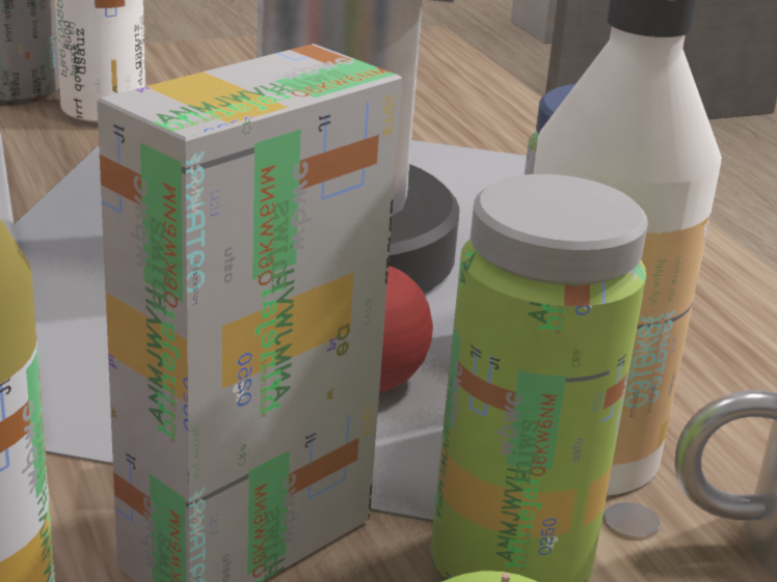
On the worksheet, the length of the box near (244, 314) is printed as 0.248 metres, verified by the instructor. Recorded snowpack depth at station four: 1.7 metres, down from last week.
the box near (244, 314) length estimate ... 0.248 metres.
